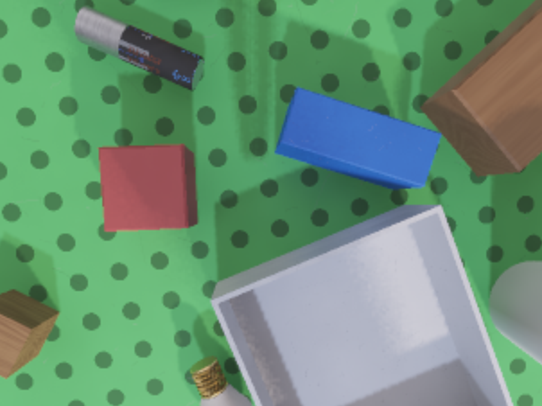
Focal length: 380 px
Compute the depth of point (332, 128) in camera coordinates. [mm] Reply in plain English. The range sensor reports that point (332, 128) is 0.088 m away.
The camera is 88 mm from point (332, 128).
